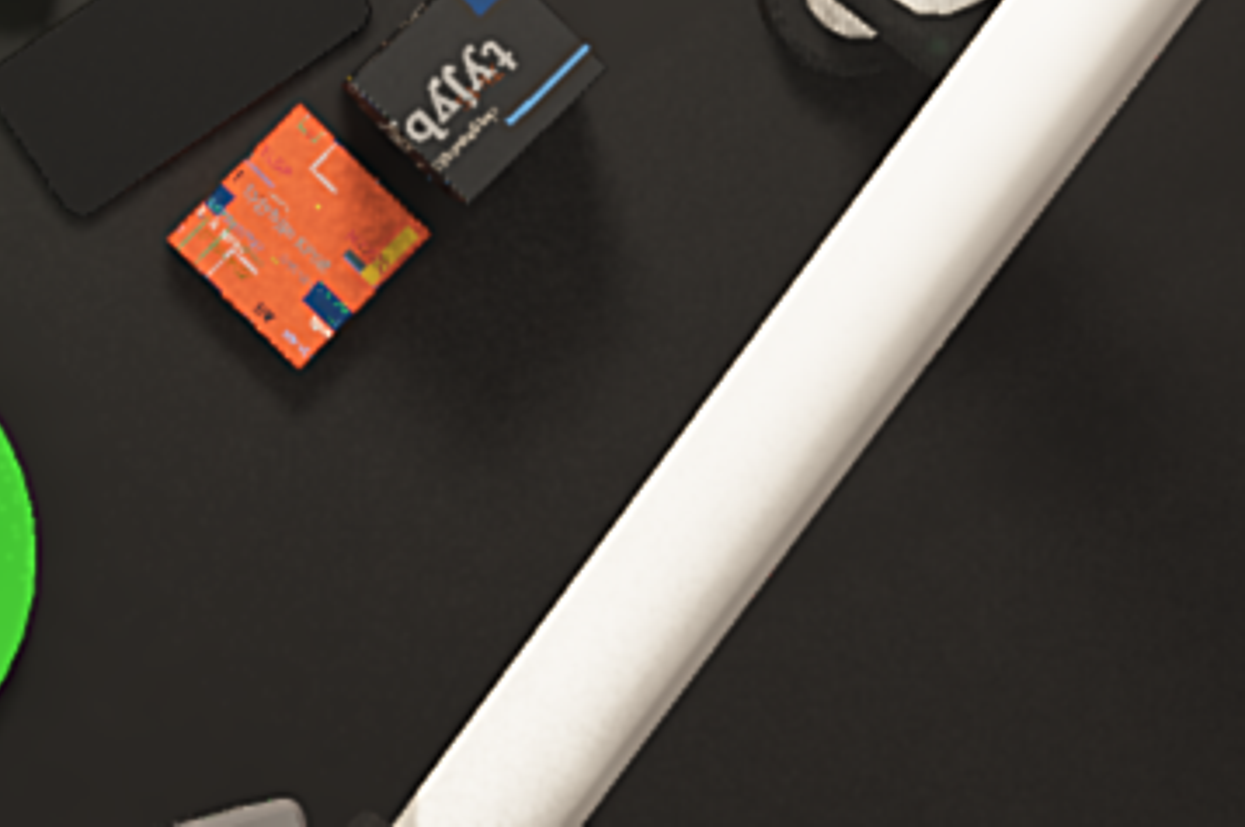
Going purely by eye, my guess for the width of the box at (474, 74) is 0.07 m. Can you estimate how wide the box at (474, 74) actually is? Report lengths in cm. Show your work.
Distance ≈ 139.7 cm
Edges: (402, 148), (547, 3)
Apparent size = √((547 - 402)² + (148 - 3)²) = 205 px
Focal length ≈ 3680 px
Physical size = distance · apparent size / focal length = 139.7 · 205 / 3680 = 7.8 cm
